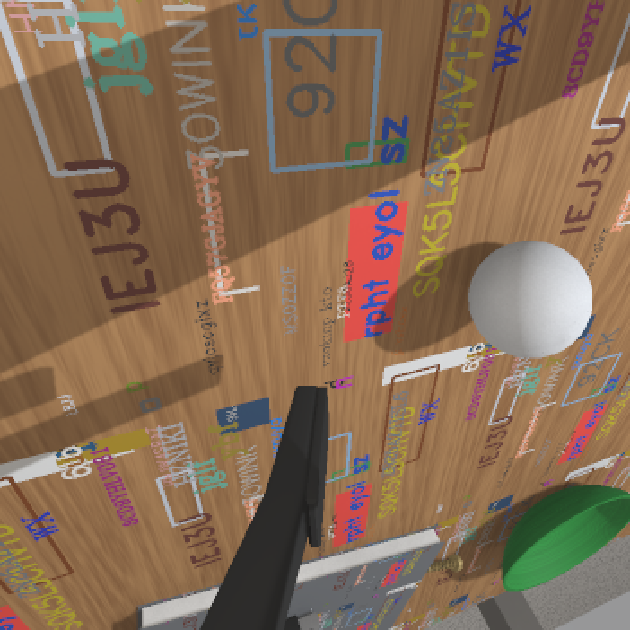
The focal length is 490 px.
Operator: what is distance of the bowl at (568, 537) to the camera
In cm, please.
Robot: 40.2
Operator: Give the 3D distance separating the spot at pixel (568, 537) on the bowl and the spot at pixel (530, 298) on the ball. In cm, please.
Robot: 34.5
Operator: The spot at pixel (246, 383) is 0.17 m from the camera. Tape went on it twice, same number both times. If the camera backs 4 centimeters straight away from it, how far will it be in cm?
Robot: 21
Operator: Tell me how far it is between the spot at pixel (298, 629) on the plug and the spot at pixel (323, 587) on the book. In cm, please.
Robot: 2.6
